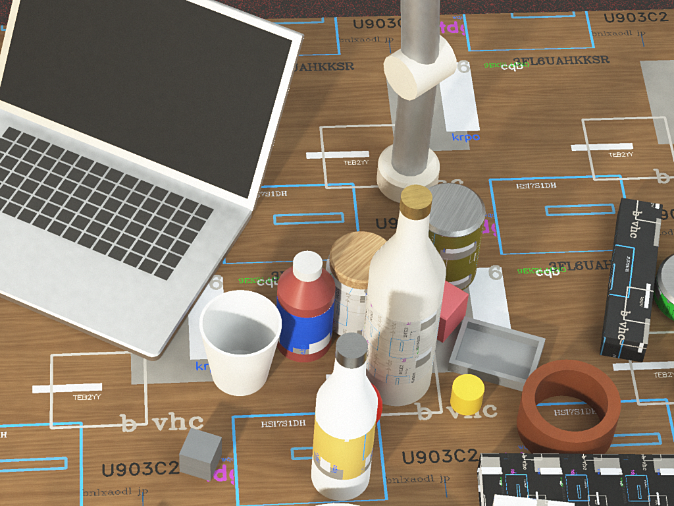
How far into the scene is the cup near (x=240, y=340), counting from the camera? 222 cm.
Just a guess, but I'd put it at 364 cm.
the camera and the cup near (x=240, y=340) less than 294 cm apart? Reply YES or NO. YES.
